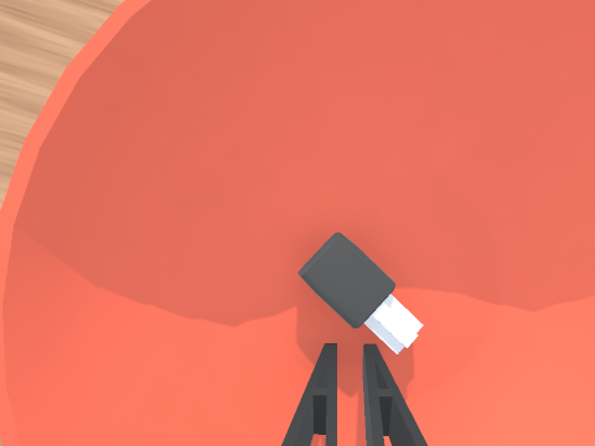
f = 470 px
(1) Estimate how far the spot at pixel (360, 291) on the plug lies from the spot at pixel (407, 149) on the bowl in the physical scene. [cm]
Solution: Straight-line distance, the spot at pixel (407, 149) on the bowl to the spot at pixel (360, 291) on the plug: 4.8 centimeters.
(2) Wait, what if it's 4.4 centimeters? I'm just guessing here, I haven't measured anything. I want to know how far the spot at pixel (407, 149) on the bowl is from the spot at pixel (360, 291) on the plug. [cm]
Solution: The distance from the spot at pixel (407, 149) on the bowl to the spot at pixel (360, 291) on the plug is 4.8 centimeters.
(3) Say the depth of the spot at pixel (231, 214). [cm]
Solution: The distance from the camera to the spot at pixel (231, 214) is 14 centimeters.
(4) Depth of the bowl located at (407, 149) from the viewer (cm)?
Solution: The depth of the bowl located at (407, 149) is 14.7 centimeters.
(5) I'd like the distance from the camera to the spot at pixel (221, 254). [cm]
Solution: Relative to the camera, the spot at pixel (221, 254) sits at a depth of 14 centimeters.
